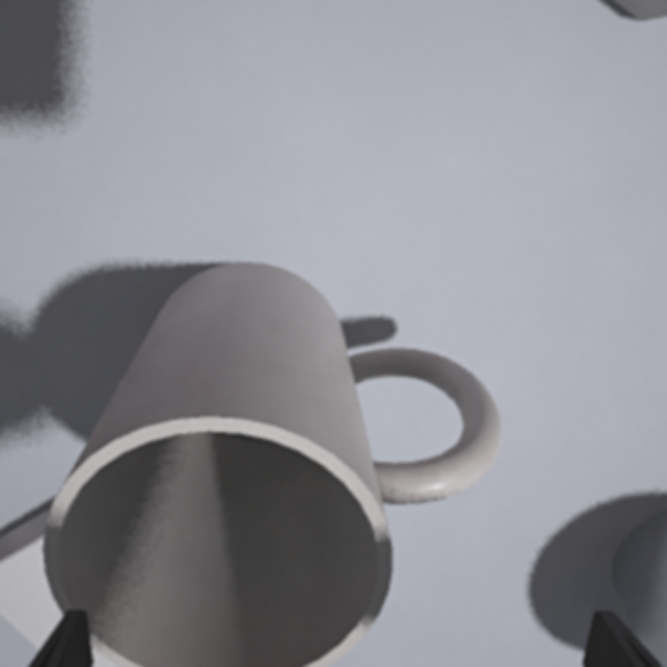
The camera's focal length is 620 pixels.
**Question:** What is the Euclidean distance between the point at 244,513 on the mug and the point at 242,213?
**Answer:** It's about 10.2 cm.

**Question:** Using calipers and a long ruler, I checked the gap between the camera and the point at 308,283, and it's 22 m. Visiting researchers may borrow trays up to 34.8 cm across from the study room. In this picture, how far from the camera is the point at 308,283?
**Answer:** That 22 m doesn't fit this picture. I'd estimate 22.4 cm.

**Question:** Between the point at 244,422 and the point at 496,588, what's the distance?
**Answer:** Roughly 21.6 cm in a straight line.

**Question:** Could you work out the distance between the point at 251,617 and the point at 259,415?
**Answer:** Roughly 7.2 cm in a straight line.

